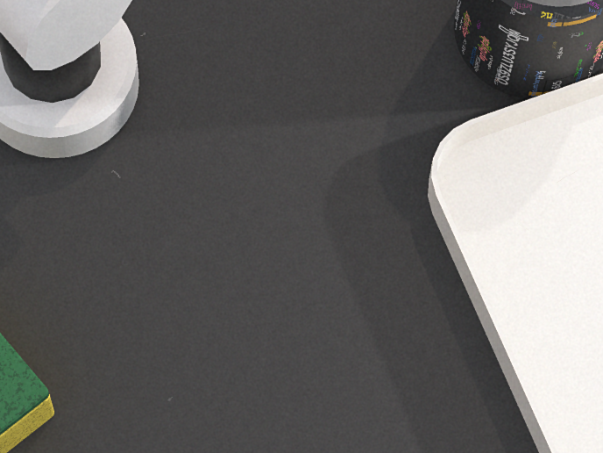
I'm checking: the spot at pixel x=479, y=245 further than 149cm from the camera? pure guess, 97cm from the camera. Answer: no
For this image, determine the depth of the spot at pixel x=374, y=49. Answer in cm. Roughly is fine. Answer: 122cm
